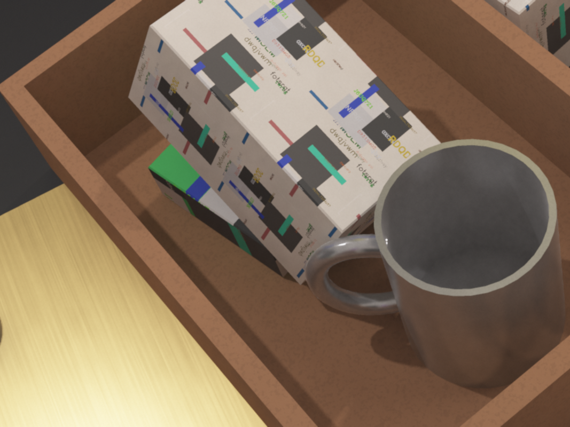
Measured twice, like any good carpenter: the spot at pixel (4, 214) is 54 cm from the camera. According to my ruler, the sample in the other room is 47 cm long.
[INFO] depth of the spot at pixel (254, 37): 44.3 cm
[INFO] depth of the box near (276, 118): 43.4 cm
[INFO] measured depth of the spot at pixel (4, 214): 54 cm
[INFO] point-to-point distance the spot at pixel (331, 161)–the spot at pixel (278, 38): 4.7 cm
